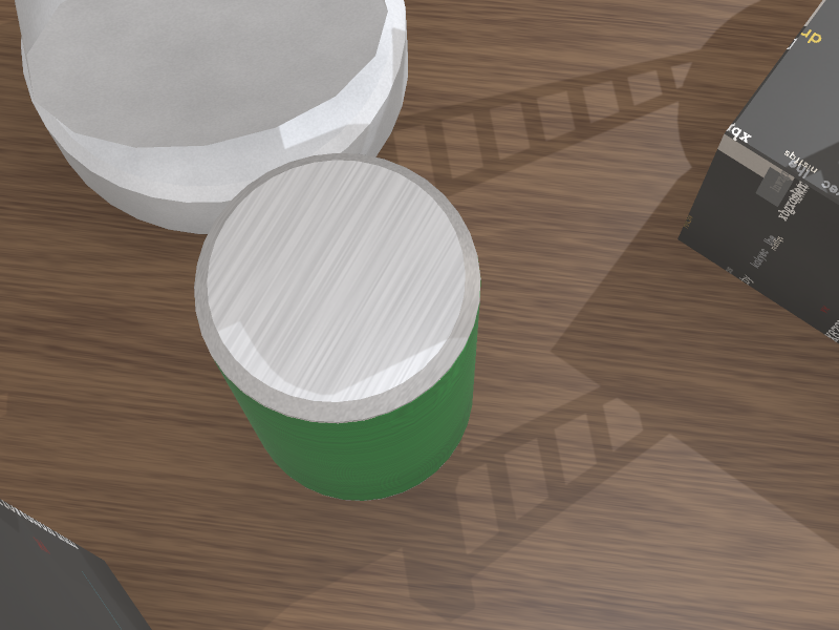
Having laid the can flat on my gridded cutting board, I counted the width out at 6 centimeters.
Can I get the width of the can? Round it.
6 centimeters
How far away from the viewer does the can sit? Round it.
27 centimeters
